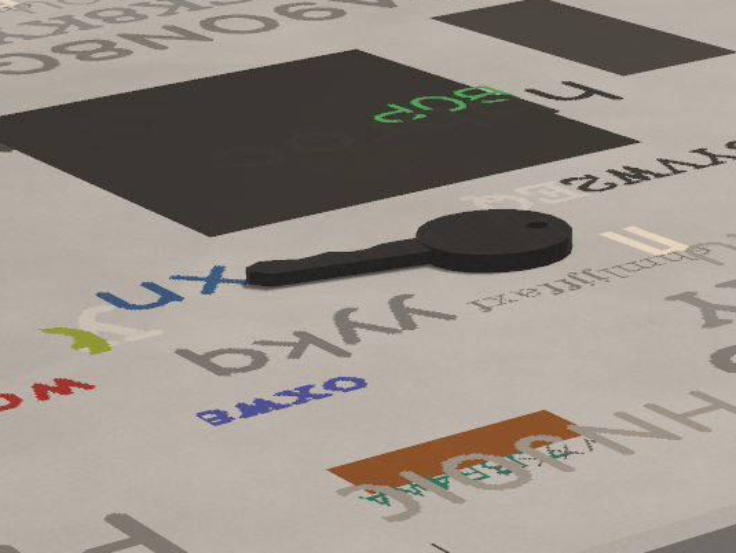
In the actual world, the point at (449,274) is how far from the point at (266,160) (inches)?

3.4 inches

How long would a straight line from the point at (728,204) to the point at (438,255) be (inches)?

2.5 inches

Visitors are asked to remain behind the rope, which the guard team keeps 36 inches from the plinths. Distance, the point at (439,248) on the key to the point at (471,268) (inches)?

0.3 inches

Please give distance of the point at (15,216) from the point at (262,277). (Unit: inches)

2.7 inches

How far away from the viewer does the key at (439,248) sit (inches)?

20.6 inches

